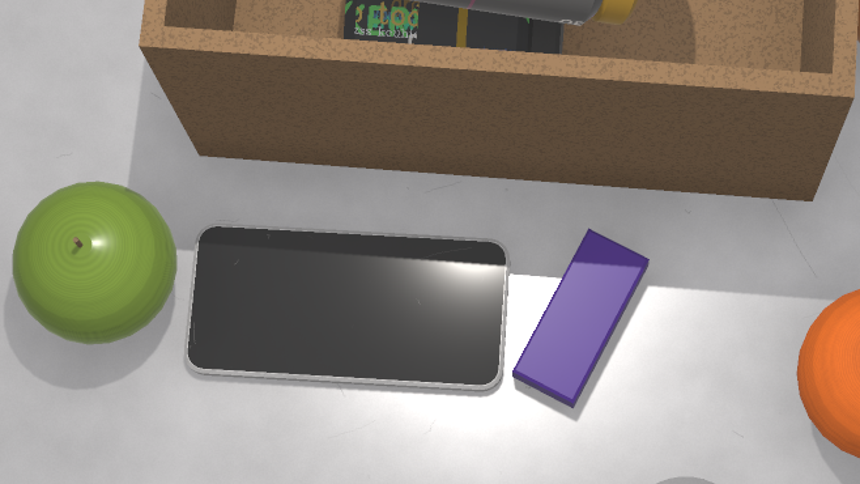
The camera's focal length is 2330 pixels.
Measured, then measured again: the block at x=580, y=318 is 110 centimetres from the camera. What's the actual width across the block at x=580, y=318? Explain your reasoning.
Distance ~ 110.0 cm (as stated)
Edges: (549, 301), (612, 334)
Apparent span = sqrt((612 - 549)**2 + (334 - 301)**2) = 71 px
True span = distance * apparent span / focal length = 110.0 * 71 / 2330 = 3.4 cm
